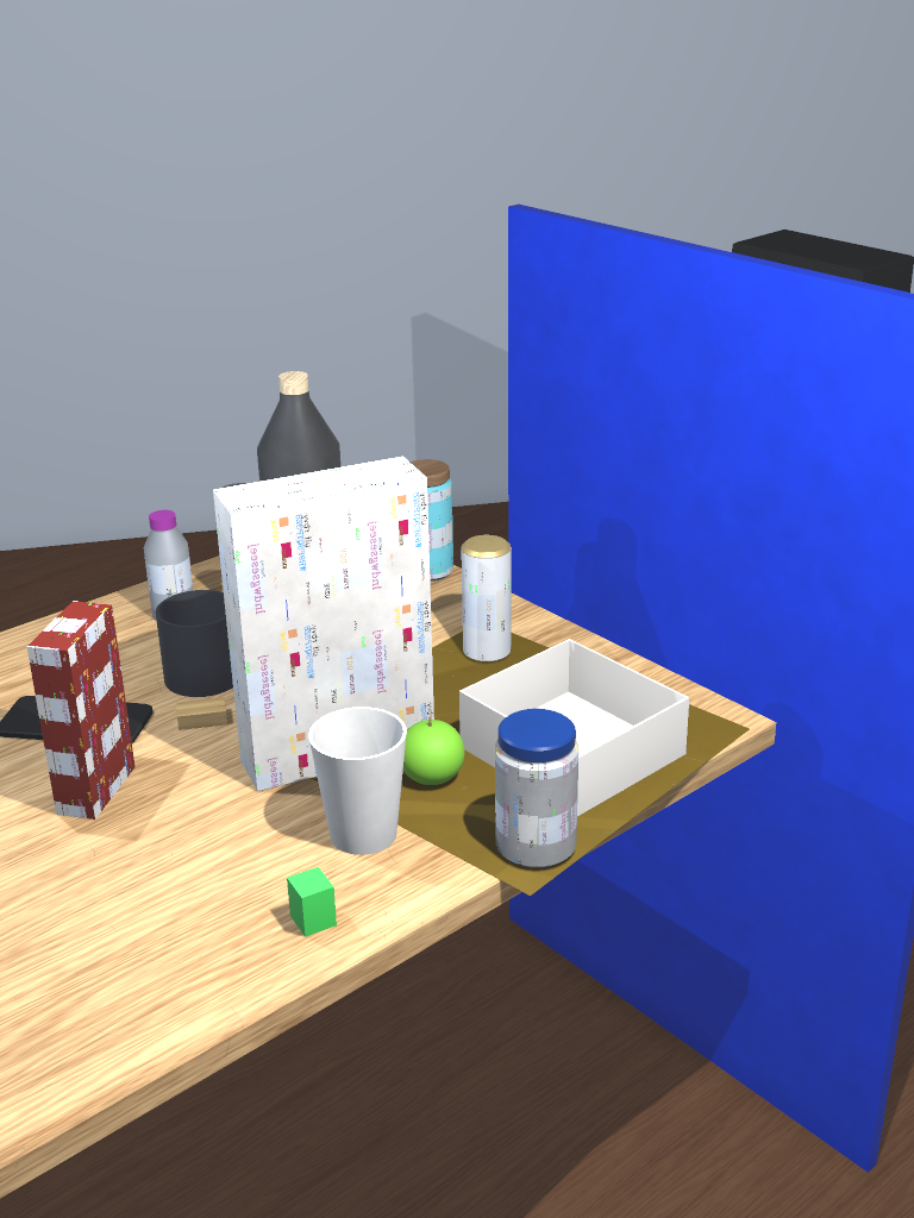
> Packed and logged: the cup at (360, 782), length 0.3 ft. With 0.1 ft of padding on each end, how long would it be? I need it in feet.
0.5
